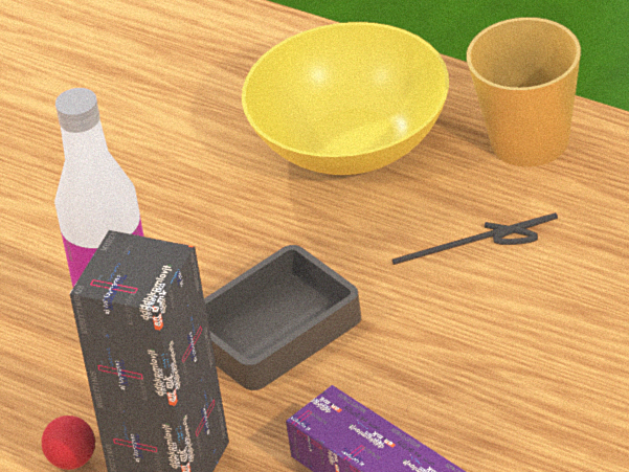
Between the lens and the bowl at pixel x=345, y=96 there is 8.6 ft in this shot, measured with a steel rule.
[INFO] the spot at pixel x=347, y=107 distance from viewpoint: 8.6 ft
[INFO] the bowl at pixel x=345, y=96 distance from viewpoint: 8.6 ft
